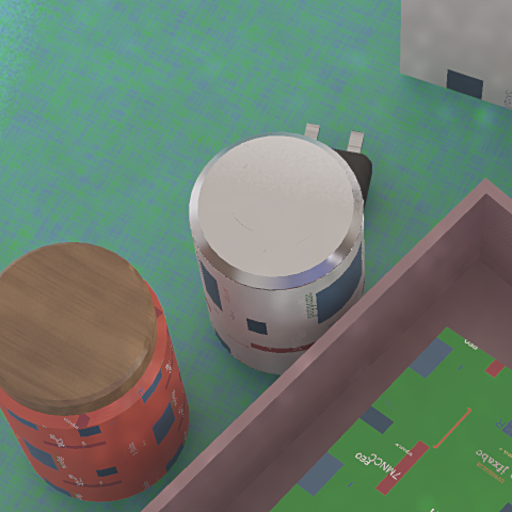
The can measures 2.9 inches across.
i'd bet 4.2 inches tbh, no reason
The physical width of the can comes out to 2.9 inches.
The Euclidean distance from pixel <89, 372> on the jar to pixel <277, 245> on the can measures 3.9 inches.
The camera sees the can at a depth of 31.6 inches.
